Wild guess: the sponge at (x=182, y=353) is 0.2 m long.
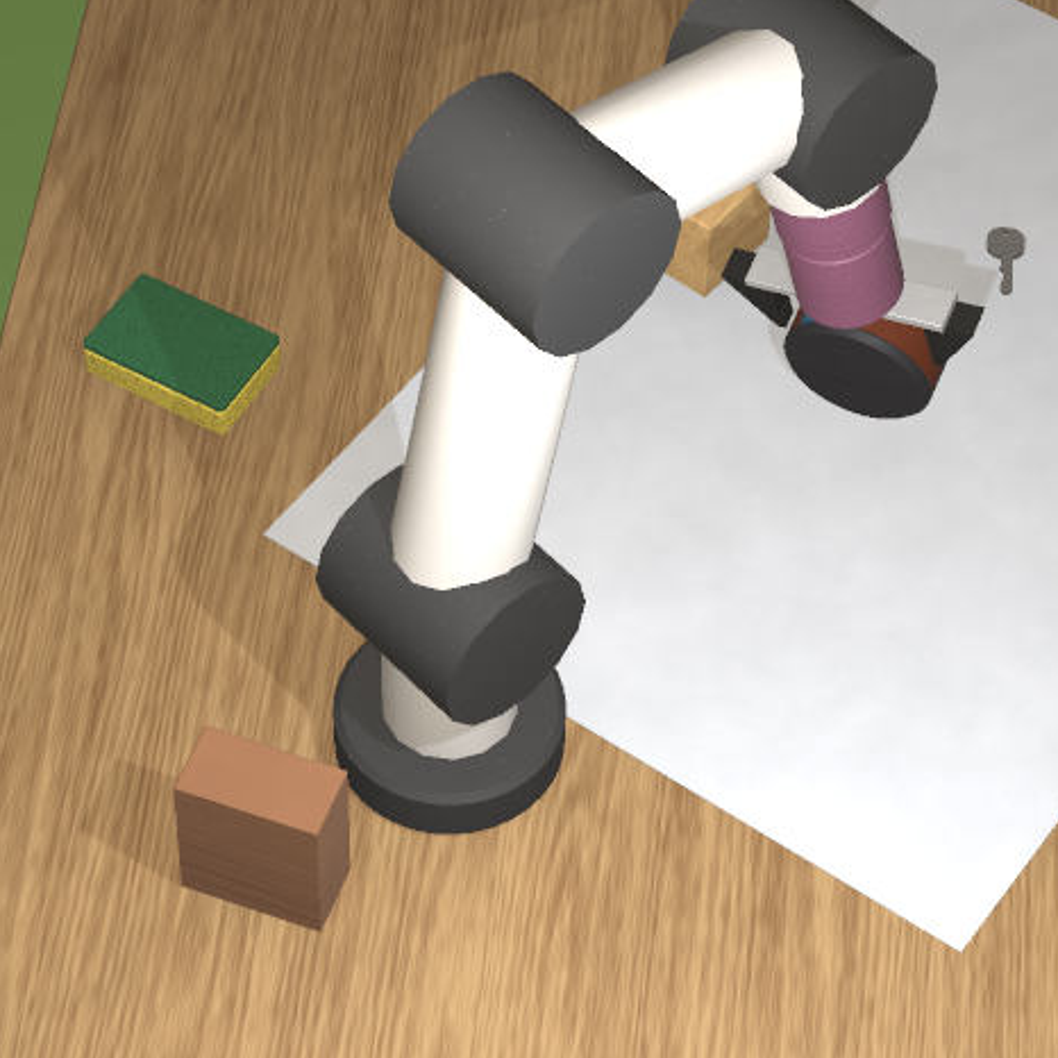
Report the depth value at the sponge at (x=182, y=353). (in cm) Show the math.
Actual size ≈ 9.8 cm
Edge pixels: (106, 316), (259, 390)
Apparent size = √((259 − 106)² + (390 − 316)²) = 170 px
Focal length ≈ 4080 px
Distance from the camera = focal length × actual size ÷ apparent size = 4080 × 9.8 ÷ 170 = 235.2 cm
